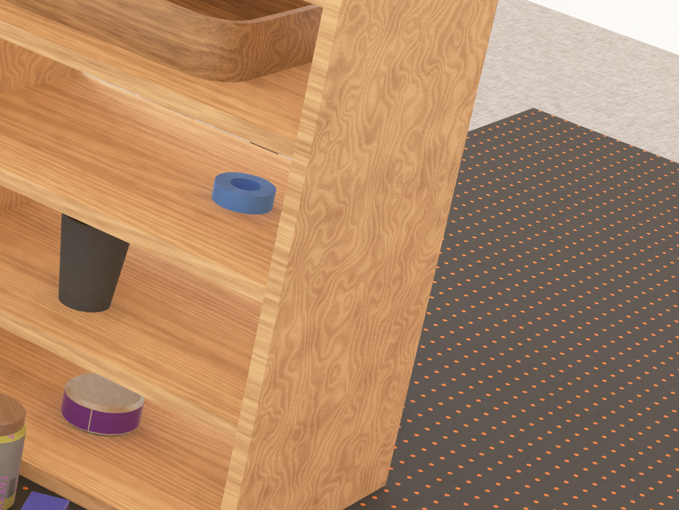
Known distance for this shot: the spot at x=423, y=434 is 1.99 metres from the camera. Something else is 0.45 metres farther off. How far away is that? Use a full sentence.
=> Going by the figure you gave, it's 2.44 metres.
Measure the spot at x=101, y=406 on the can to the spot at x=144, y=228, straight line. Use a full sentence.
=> As the crow flies, the spot at x=101, y=406 on the can to the spot at x=144, y=228 is 0.21 metres.
